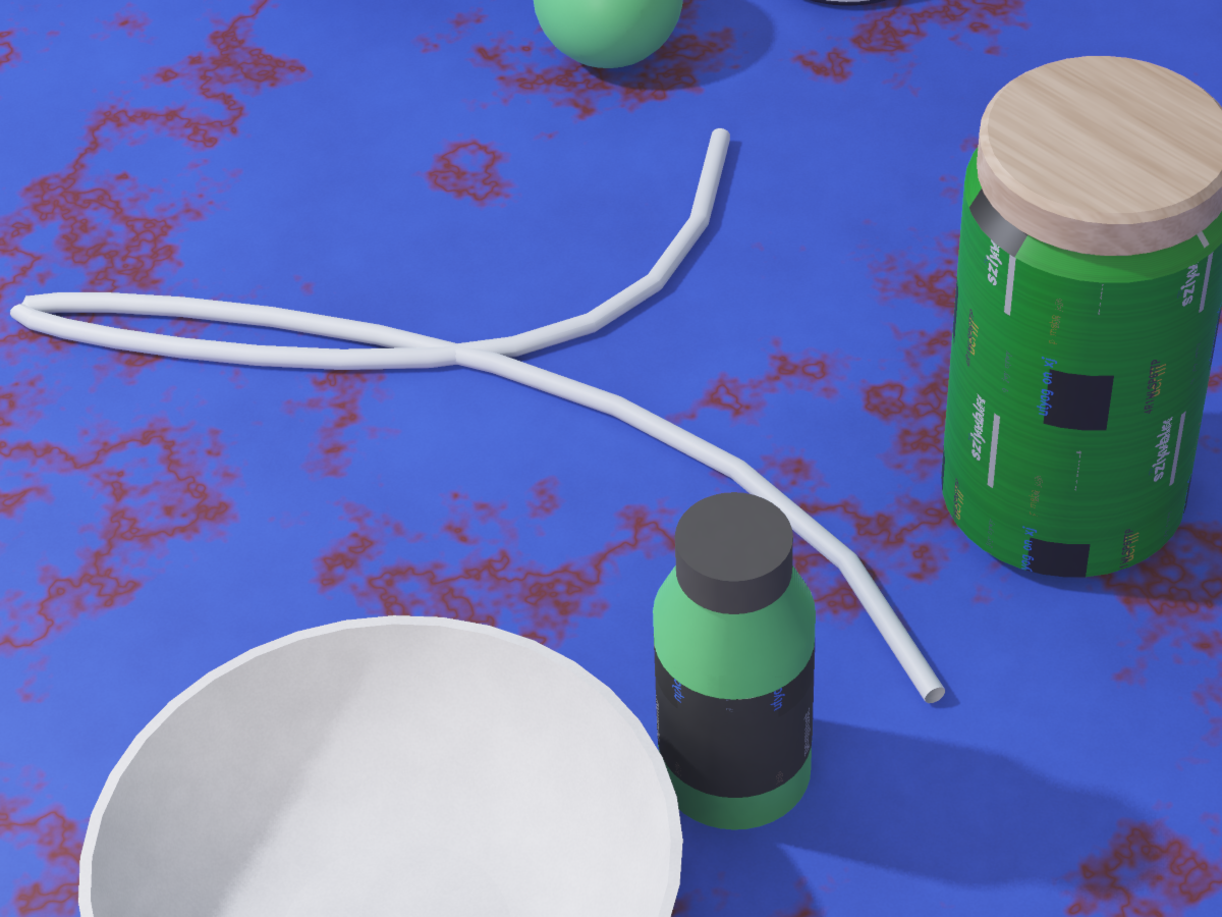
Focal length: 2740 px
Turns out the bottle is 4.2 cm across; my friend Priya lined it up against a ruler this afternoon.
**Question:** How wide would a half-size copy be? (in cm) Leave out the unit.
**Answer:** 2.1

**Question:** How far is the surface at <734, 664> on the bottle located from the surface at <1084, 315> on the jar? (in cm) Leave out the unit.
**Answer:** 13.4

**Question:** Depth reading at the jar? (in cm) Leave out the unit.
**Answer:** 73.2

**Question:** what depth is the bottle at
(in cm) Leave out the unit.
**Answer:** 70.9

